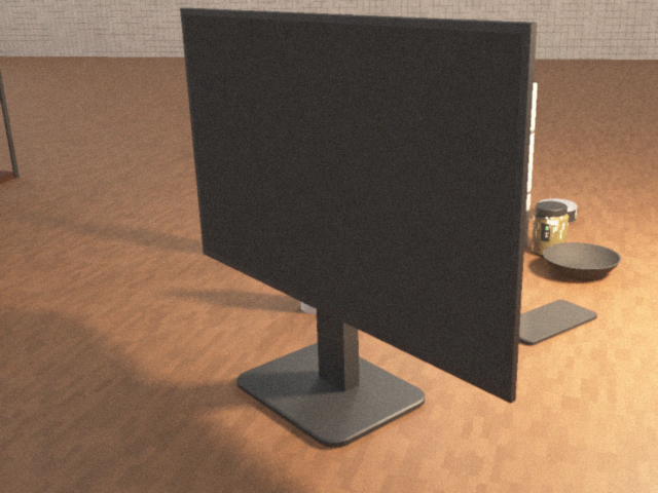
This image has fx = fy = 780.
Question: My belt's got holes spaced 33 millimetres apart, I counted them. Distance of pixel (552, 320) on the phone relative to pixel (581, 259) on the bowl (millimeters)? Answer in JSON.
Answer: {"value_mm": 278}

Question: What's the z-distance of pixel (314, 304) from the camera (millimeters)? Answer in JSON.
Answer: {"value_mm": 1006}

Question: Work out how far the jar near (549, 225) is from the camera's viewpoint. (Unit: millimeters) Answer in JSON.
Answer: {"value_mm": 1443}

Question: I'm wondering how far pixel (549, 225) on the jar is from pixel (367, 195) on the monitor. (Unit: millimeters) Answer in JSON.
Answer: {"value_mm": 680}

